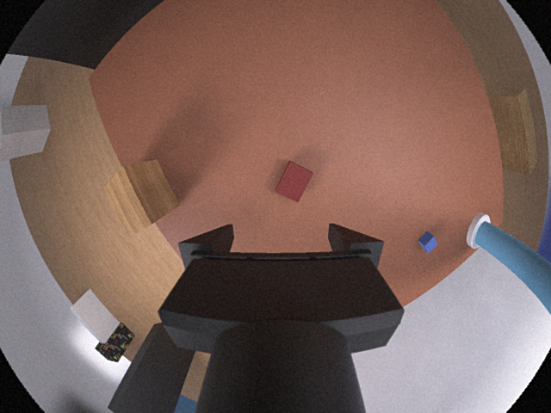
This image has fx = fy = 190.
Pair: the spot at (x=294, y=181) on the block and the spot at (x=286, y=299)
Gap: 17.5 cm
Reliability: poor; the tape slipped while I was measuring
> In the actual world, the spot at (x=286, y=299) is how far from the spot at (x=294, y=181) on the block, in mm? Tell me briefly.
Just about 199 mm.
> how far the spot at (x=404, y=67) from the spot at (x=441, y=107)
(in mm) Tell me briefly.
Somewhere around 100 mm.
